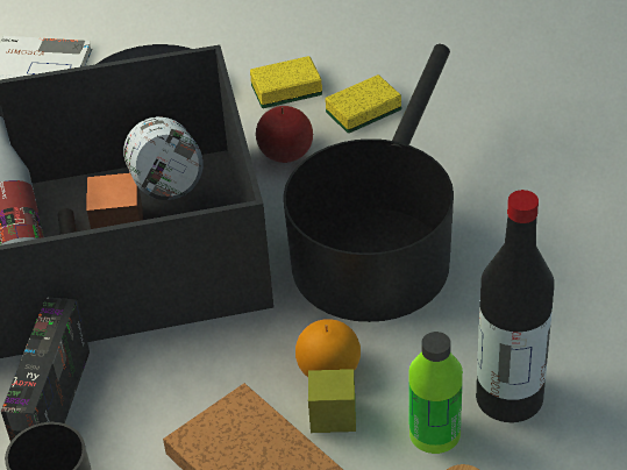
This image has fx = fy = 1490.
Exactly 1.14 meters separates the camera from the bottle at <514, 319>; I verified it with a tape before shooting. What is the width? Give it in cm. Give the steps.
Distance = 114.0 cm (given)
Edges: (481, 304), (551, 307)
Size in pixels = sqrt((551 - 481)^2 + (307 - 304)^2) = 70 px
Real size = distance * size in pixels / focal length = 114.0 * 70 / 1490 = 5.4 cm
